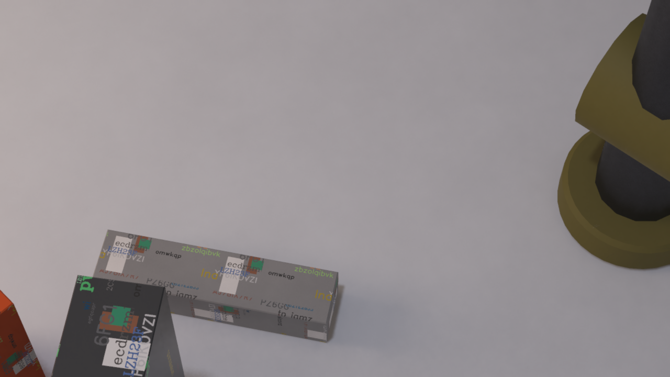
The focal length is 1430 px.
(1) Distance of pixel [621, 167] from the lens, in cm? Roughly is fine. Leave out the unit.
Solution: 108
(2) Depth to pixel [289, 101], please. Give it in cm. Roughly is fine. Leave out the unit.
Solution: 122
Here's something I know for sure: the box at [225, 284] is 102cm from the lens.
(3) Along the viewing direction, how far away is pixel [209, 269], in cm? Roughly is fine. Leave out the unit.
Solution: 103
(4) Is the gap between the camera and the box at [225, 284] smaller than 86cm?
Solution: nope
